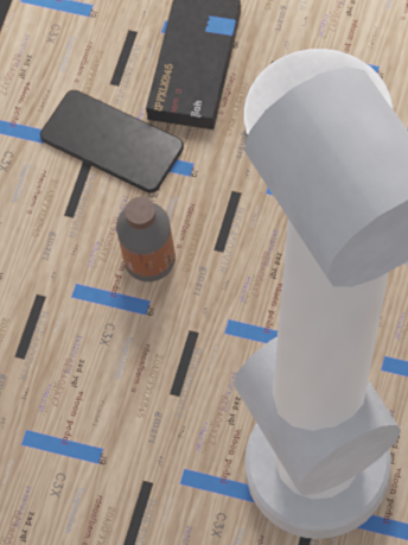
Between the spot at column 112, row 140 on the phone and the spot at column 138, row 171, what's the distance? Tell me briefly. They're about 0.05m apart.
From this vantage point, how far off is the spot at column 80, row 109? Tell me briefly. 2.12m from the camera.
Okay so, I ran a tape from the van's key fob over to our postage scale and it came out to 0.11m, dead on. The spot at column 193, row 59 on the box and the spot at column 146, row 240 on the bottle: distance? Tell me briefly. Just about 0.25m.
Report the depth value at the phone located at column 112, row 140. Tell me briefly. 2.1m, roughly.
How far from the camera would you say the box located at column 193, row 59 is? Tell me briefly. 2.11m.
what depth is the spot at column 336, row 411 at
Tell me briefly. 1.69m or so.
